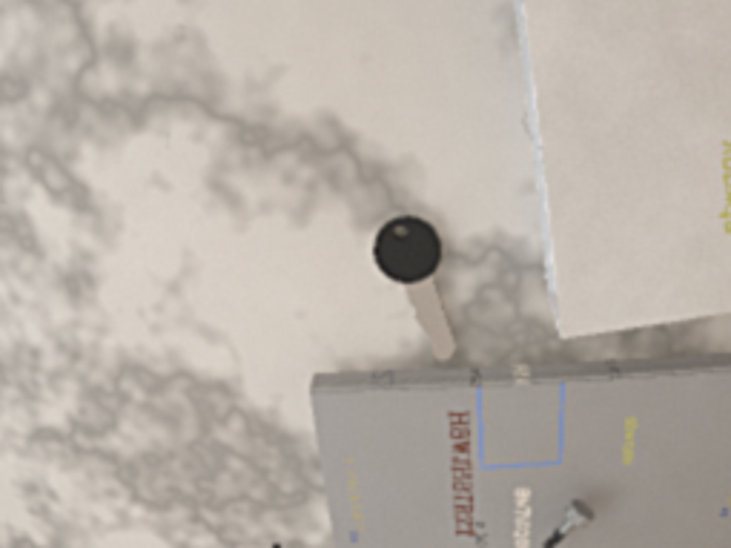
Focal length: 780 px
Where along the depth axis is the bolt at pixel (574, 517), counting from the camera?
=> 22.8 cm
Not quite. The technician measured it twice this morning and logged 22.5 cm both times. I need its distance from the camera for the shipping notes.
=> 22.5 cm
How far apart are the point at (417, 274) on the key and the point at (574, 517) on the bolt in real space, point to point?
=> 9.1 cm
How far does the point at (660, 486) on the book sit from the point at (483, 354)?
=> 7.3 cm
